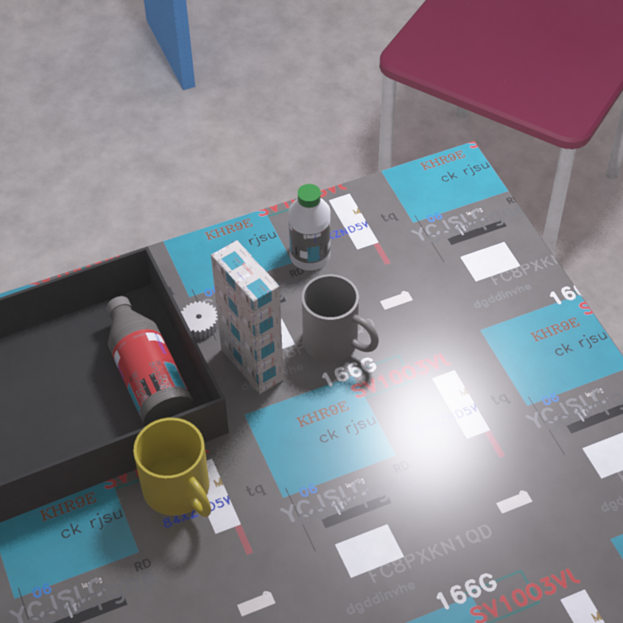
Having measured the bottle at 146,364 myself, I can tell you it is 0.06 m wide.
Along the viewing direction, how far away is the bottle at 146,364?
1.53 m.
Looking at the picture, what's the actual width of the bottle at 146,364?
0.06 m.
